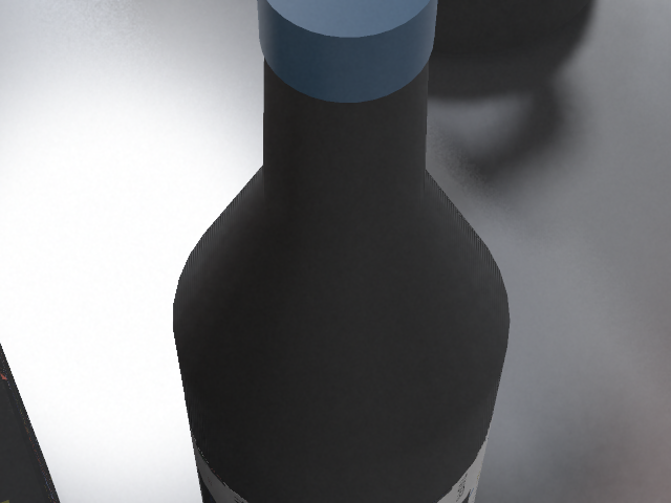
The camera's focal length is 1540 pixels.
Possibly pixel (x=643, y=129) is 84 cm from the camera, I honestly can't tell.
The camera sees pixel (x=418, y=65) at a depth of 26 cm.
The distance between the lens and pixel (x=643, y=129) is 60 cm.
